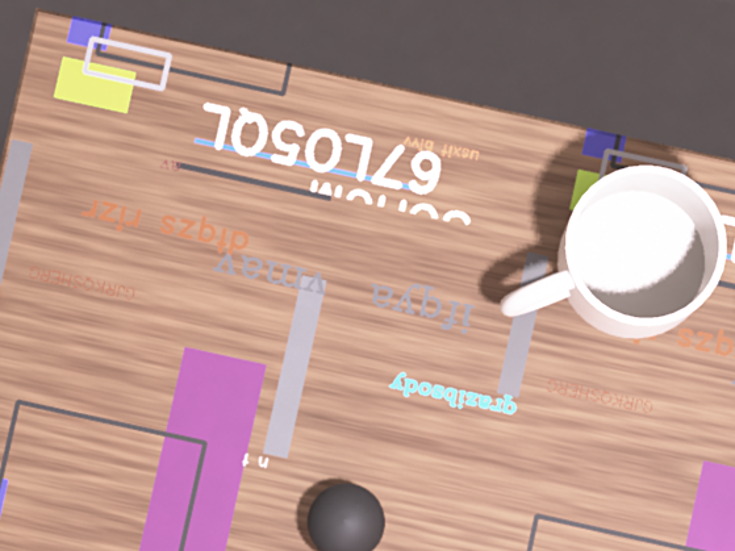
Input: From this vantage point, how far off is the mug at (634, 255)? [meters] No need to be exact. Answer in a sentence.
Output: The depth is 1.9 meters.
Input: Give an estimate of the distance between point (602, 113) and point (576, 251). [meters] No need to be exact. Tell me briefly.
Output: Looks like 0.8 meters.
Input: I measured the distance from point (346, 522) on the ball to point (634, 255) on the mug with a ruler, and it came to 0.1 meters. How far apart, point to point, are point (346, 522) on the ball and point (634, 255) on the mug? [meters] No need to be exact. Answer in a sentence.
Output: It comes to 0.1 meters.
